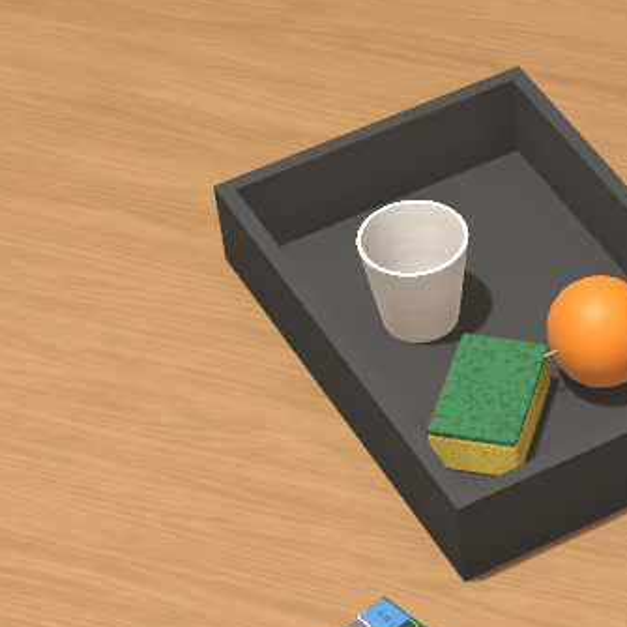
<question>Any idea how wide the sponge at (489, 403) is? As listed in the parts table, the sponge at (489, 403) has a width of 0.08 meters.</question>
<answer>0.08 meters</answer>
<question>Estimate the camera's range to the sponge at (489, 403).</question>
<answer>2.41 meters</answer>
